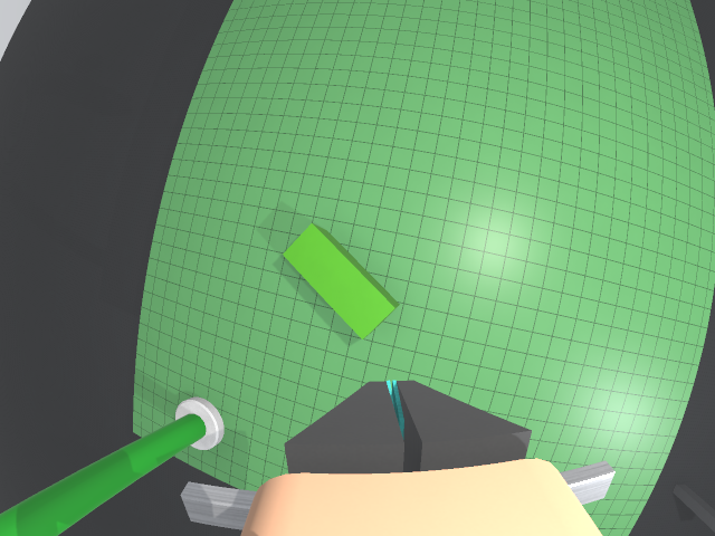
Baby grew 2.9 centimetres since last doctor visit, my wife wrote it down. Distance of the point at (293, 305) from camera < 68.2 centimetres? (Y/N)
Y
